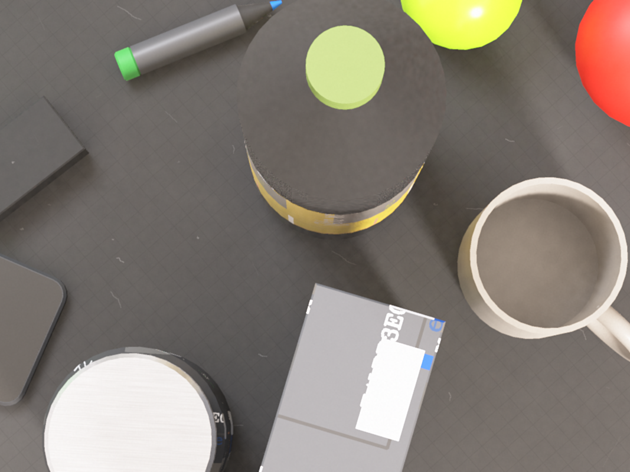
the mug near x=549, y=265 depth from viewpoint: 108 centimeters
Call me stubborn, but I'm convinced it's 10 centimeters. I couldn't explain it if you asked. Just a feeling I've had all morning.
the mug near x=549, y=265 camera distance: 108 centimeters
